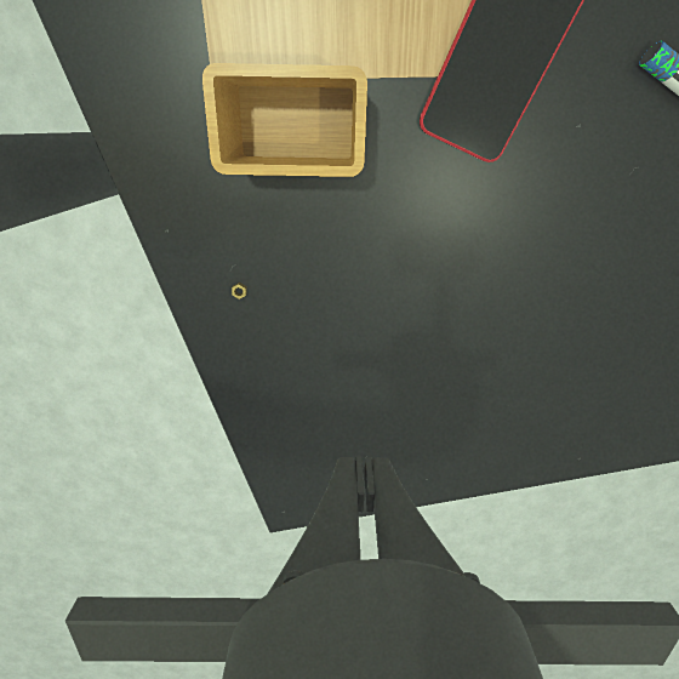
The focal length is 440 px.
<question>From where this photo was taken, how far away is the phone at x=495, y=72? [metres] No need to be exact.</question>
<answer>0.34 metres</answer>
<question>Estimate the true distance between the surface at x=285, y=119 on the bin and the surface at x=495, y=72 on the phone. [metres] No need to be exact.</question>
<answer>0.17 metres</answer>
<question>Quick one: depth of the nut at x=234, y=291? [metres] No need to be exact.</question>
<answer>0.42 metres</answer>
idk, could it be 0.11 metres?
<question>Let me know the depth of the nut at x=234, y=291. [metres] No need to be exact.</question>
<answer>0.42 metres</answer>
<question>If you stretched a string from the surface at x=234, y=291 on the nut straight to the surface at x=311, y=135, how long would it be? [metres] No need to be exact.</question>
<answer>0.16 metres</answer>
